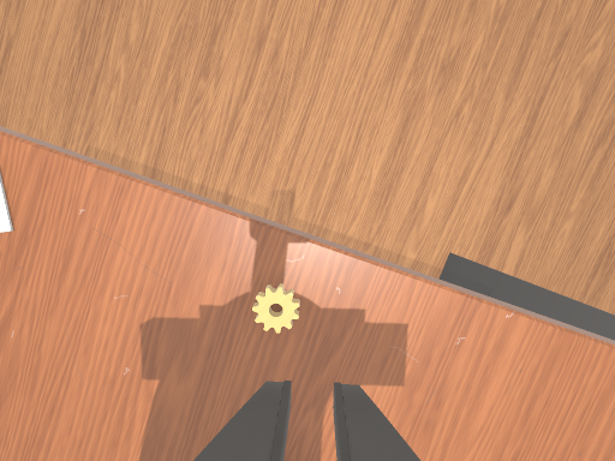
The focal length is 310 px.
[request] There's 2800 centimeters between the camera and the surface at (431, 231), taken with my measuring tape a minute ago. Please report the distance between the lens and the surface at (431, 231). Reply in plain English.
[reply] It looks closer to 108 centimeters, so I'd double-check that 2800 centimeters.
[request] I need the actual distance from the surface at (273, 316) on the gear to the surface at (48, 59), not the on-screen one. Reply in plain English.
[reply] Roughly 133.1 centimeters.
